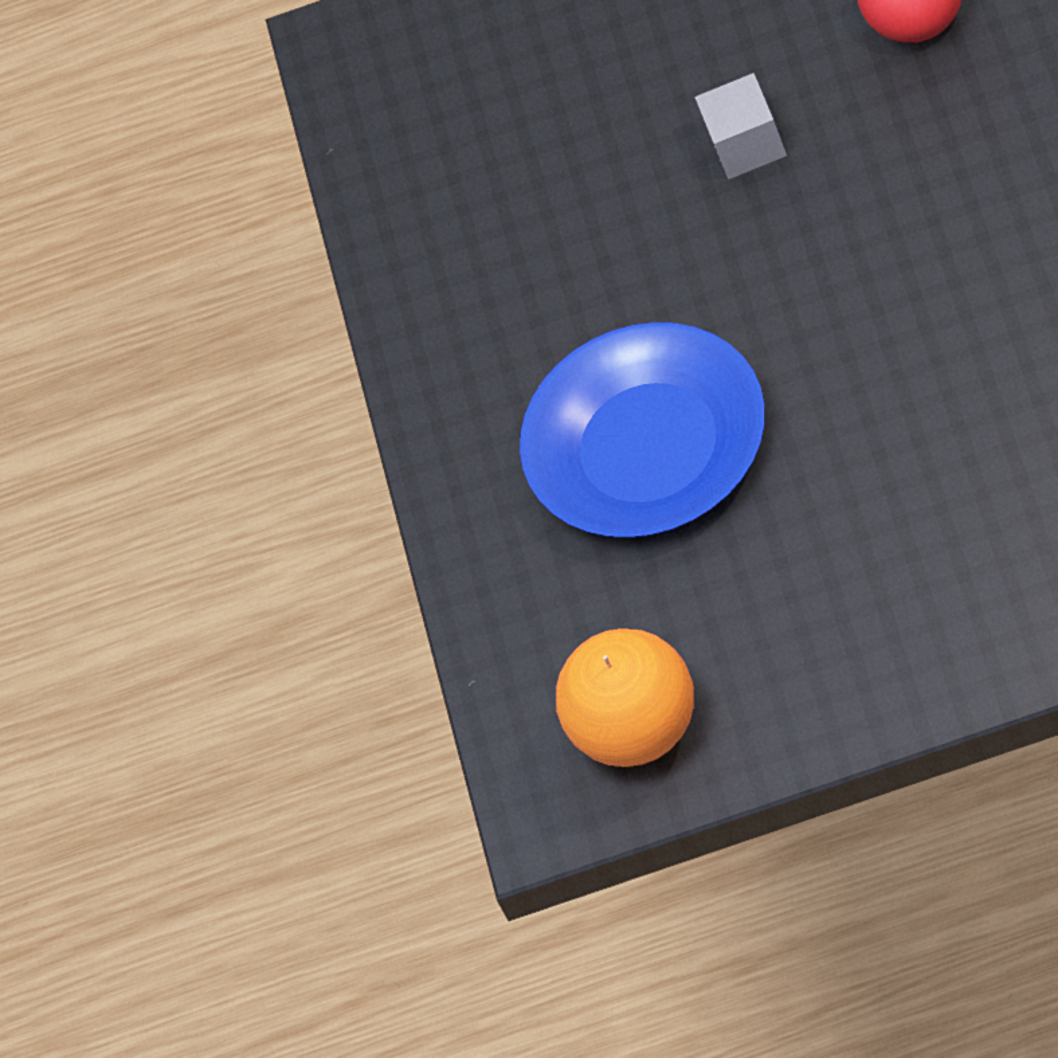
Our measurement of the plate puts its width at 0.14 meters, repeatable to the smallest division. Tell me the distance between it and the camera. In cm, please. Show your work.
Physical size ≈ 14.0 cm (as stated)
Endpoints: (526, 479), (756, 380)
Size in pixels = √((756 - 526)² + (479 - 380)²) = 250 px
Focal length ≈ 5800 px
Depth = focal length · physical size / size in pixels = 5800 · 14.0 / 250 = 324.8 cm
